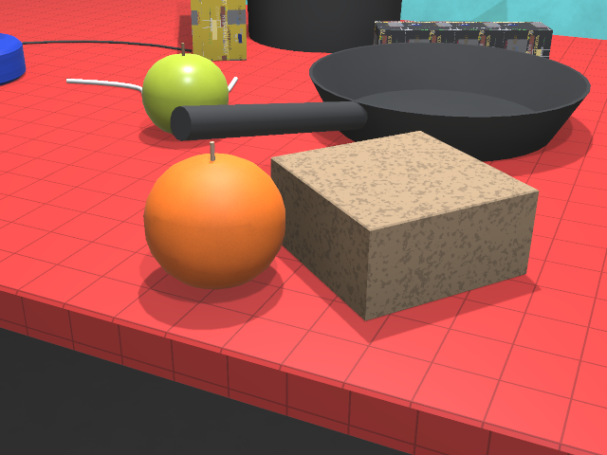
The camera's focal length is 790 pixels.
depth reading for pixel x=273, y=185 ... 43 cm
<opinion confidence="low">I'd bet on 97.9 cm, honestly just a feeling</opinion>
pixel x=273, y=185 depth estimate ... 43 cm
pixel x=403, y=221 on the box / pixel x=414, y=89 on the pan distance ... 41.7 cm
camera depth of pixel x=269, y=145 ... 65.3 cm
